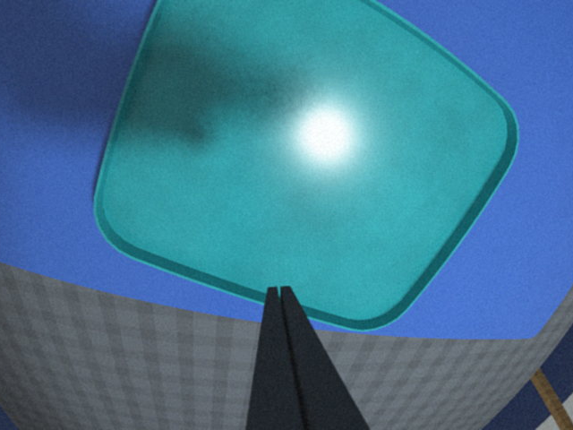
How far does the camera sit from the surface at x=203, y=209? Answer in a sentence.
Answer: The distance between the lens and the surface at x=203, y=209 is 8.6 in.
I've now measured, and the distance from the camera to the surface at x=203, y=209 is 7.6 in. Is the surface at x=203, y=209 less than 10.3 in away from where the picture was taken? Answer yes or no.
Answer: yes
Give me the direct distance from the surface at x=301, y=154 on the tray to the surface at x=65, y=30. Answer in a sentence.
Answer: The vector from the surface at x=301, y=154 on the tray to the surface at x=65, y=30 has a length of 5.9 in.
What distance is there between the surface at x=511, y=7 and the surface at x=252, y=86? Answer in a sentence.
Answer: The Euclidean distance from the surface at x=511, y=7 to the surface at x=252, y=86 measures 6.7 in.
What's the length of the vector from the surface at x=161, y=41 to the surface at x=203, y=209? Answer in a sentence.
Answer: Measured point to point, the surface at x=161, y=41 and the surface at x=203, y=209 are 3.8 in apart.
